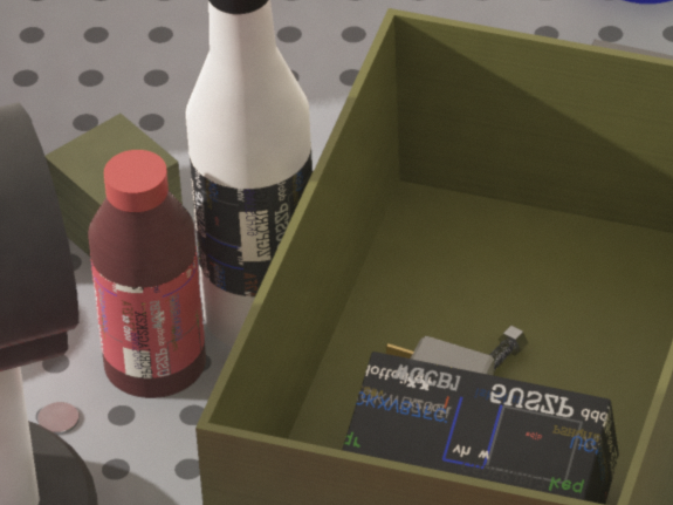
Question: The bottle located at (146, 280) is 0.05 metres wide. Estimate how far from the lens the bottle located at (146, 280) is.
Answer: approx. 1.68 metres

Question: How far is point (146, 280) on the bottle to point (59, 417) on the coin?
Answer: approx. 0.09 metres

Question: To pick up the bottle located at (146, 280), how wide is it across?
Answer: 0.05 metres

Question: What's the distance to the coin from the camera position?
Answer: approx. 1.72 metres

